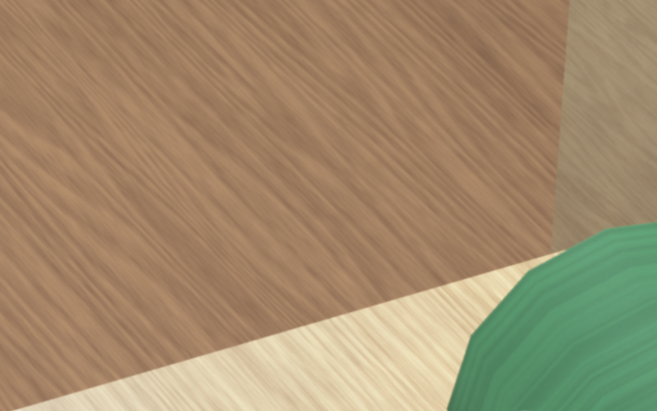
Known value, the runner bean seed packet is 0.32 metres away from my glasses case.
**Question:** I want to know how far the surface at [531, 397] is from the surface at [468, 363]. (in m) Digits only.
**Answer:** 0.04

